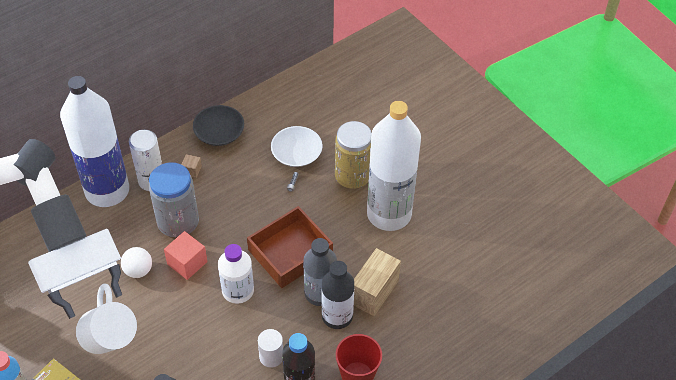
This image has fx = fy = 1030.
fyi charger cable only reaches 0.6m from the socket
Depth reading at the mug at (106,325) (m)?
1.6m
